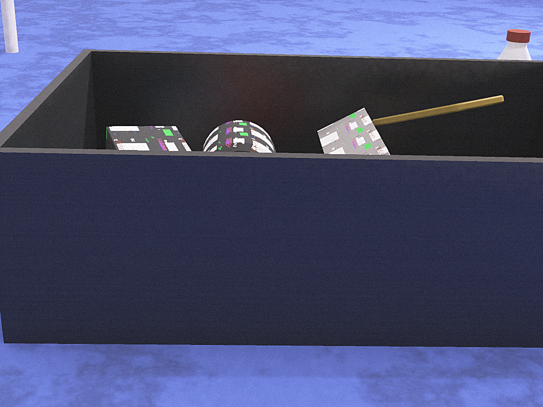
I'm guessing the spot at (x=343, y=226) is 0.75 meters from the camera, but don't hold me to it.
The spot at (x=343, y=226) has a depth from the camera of 0.604 meters.
